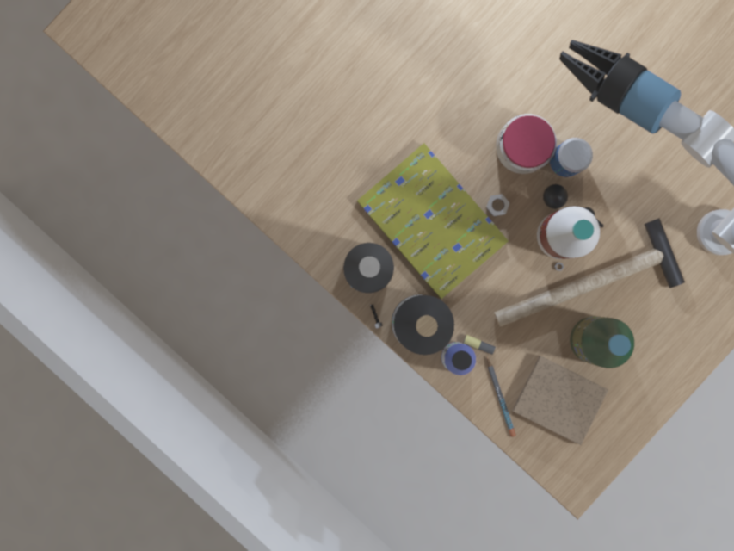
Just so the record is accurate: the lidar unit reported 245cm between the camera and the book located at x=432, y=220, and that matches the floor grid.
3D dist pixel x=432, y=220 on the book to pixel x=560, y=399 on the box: 28cm.
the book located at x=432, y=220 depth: 245cm.
